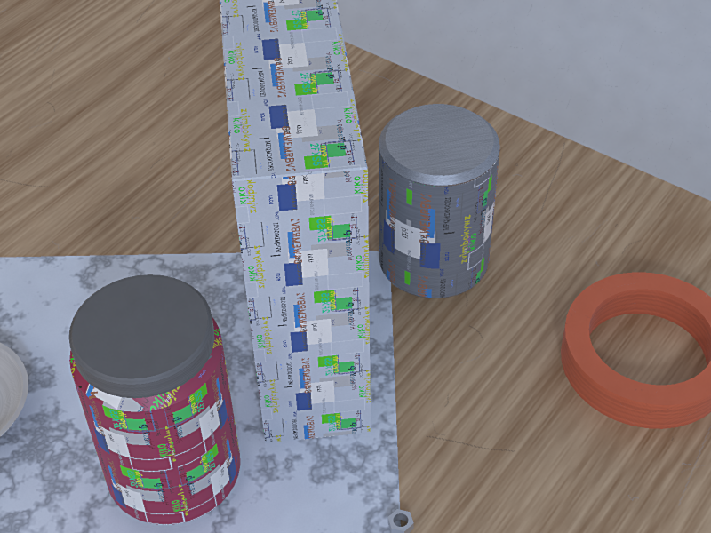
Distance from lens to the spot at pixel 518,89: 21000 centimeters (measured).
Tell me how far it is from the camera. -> Roughly 189.4 centimeters. The 21000 centimeters figure must have the wrong number or unit.
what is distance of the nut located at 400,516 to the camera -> Roughly 66.7 centimeters from the viewpoint.
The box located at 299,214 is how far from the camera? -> About 56.9 centimeters from the camera.
